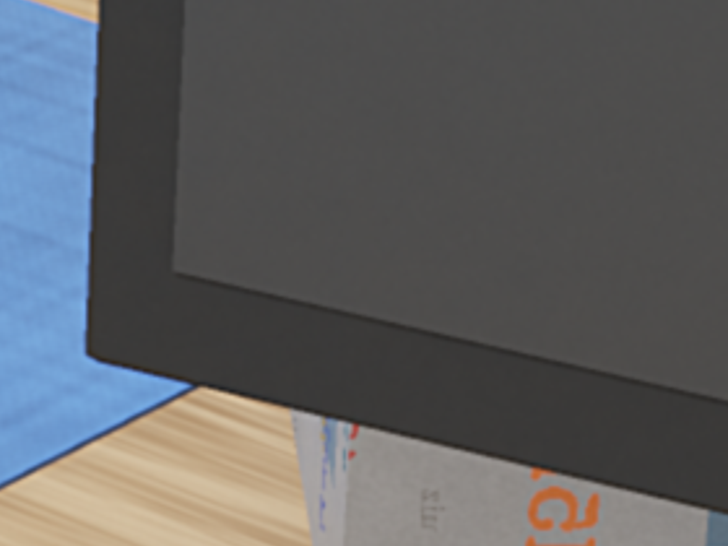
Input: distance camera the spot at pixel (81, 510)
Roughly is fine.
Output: About 27 inches from the camera.
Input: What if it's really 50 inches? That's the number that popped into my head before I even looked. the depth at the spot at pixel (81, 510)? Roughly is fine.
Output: 27 inches from the camera.
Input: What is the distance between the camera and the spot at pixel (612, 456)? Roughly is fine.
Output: Roughly 20 inches.
